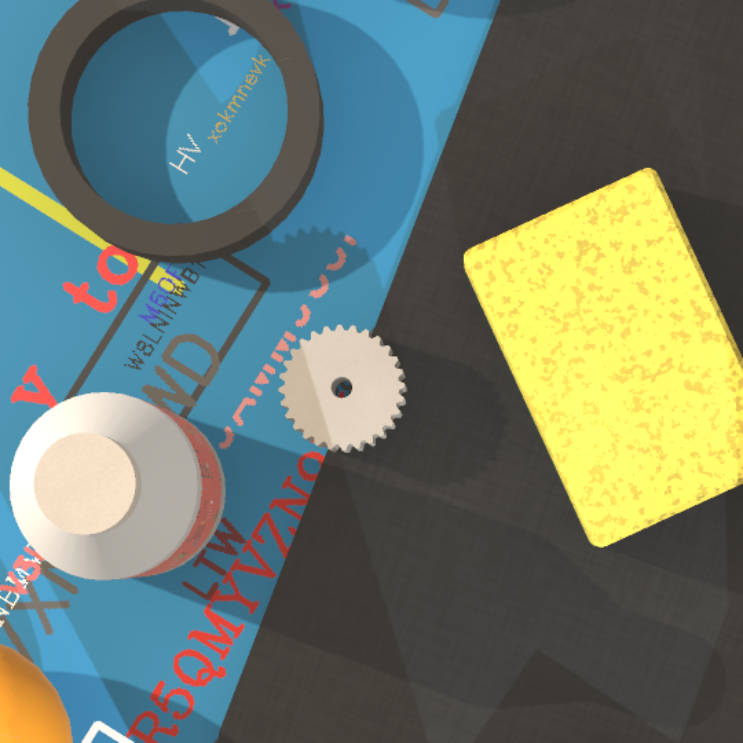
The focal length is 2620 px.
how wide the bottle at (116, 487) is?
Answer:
6 cm
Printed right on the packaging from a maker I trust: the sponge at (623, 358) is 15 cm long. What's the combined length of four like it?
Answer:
60 cm
